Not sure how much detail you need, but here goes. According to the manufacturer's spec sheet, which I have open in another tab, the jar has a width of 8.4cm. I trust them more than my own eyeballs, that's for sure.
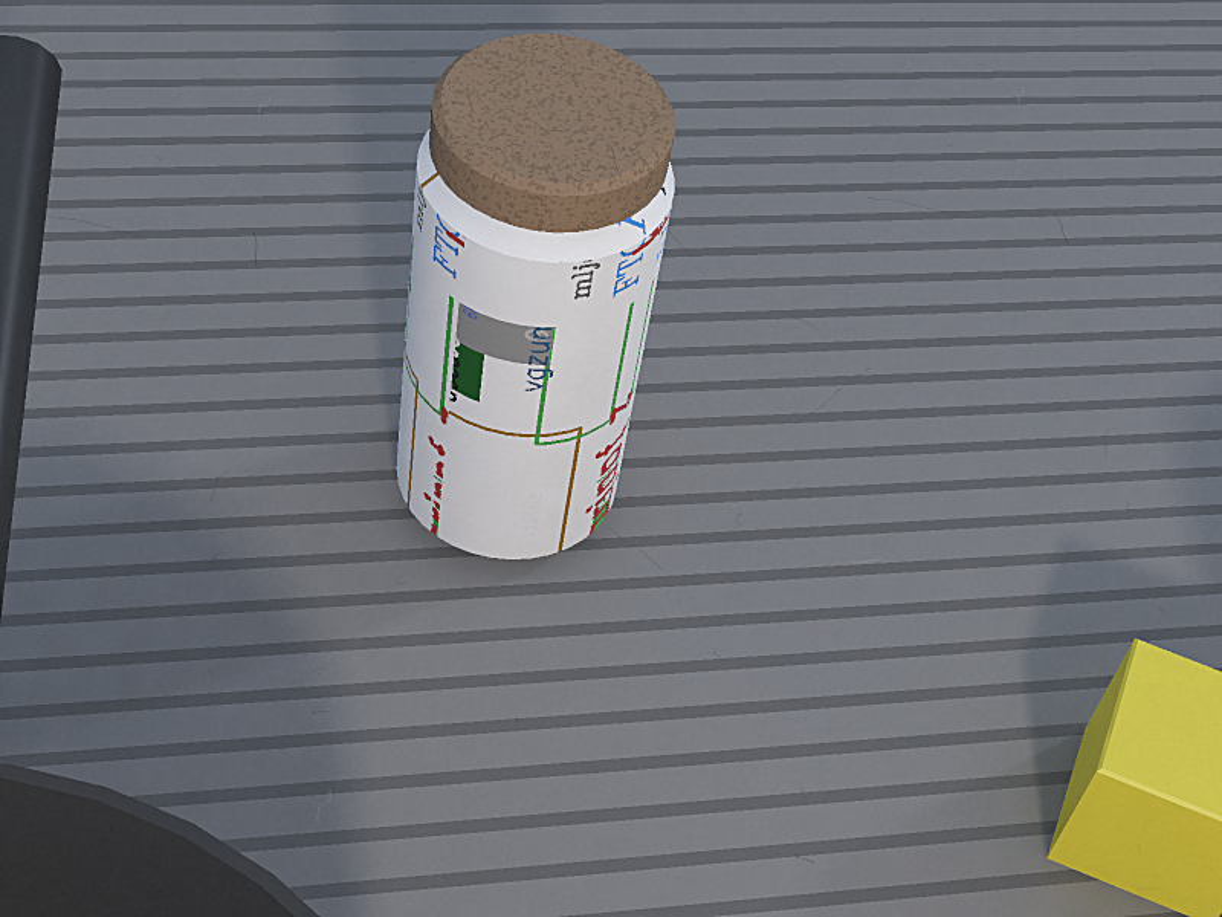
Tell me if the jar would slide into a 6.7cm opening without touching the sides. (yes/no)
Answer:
no
